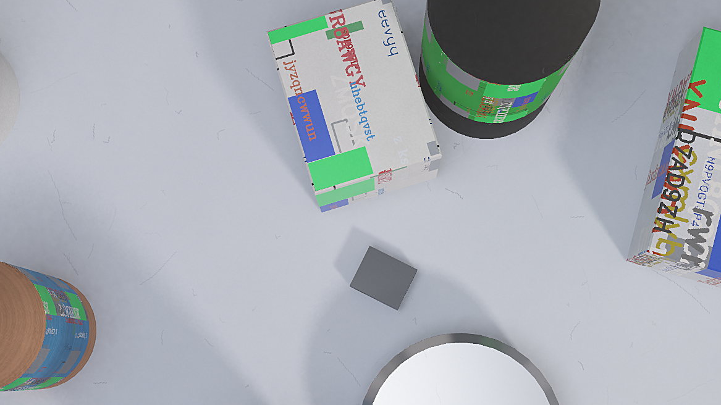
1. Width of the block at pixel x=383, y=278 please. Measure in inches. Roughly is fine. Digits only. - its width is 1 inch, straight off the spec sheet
1
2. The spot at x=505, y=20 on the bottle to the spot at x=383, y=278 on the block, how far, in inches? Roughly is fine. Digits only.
8
